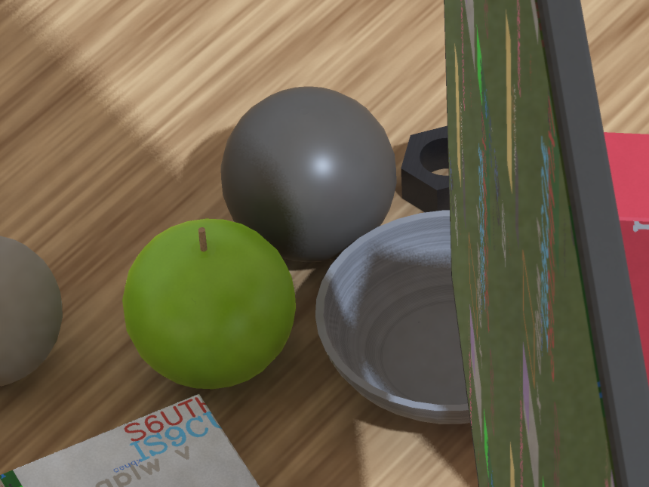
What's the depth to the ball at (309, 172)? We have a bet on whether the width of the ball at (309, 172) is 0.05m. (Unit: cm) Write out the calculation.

Real size ≈ 6.6 cm
Edge pixels: (240, 119), (380, 224)
Size in the image = √((380 - 240)² + (224 - 119)²) = 175 px
Focal length ≈ 3490 px
Distance from the camera = focal length × real size / size in the image = 3490 × 6.6 / 175 = 131.6 cm
